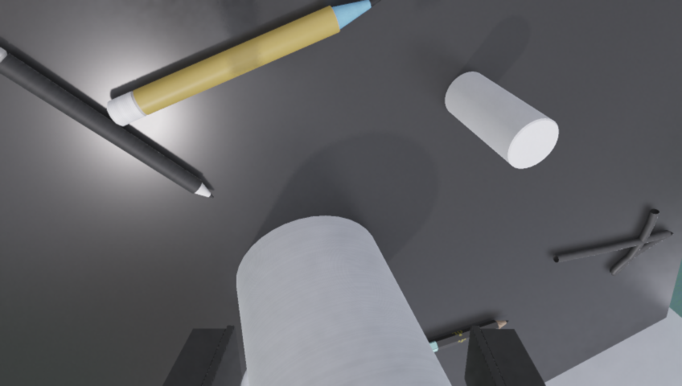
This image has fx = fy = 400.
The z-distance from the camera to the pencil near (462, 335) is 342mm.
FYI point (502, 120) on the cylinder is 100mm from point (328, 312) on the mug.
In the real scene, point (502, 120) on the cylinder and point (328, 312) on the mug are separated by 100mm, point to point.
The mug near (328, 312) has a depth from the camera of 160mm.
